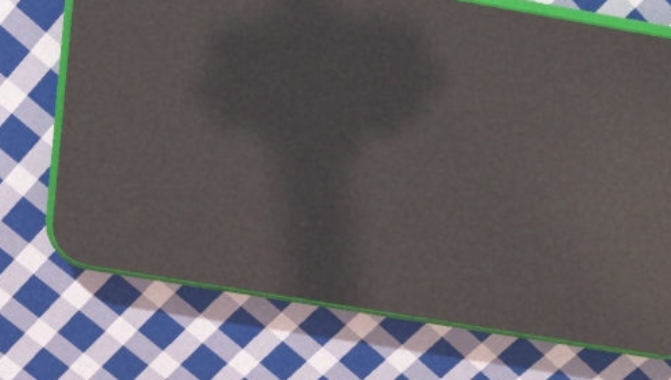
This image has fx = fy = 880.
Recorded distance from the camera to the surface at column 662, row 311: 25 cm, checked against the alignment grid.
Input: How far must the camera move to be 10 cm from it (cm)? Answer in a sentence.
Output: That would be 15 cm.
